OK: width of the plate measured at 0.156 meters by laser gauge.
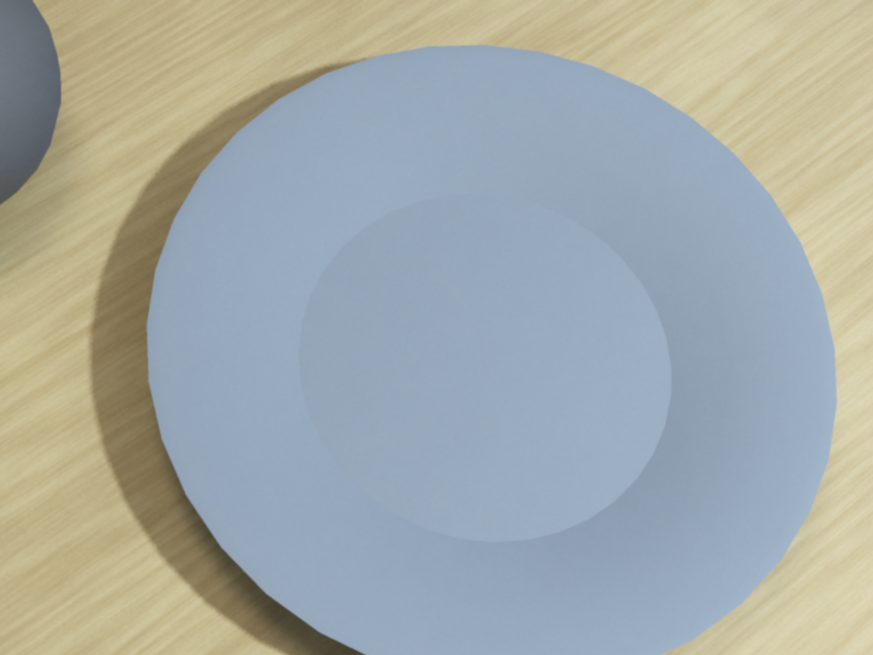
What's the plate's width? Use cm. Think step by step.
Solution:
True size ~ 15.6 cm (from the question)
No estimate is needed, so the answer is 15.6 cm.
